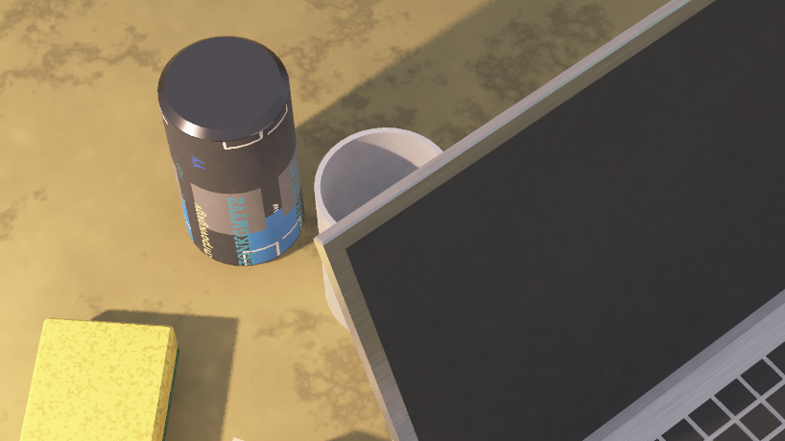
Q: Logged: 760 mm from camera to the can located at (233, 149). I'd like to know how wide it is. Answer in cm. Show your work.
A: Depth: about 76.0 cm, as given
Endpoints: (172, 158), (296, 143)
Size in the image = sqrt((296 - 172)^2 + (158 - 143)^2) = 125 px
Focal length: about 1790 px
Actual size = depth * size in the image / focal length = 76.0 * 125 / 1790 = 5.3 cm
